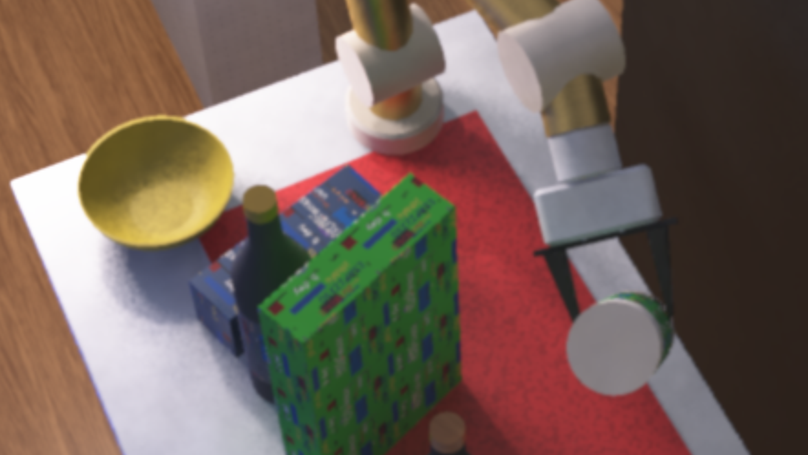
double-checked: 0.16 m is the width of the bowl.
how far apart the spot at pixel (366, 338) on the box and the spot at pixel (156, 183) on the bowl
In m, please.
0.46
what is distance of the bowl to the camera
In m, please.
2.21
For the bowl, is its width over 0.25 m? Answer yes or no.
No
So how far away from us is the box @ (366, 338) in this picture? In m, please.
1.84
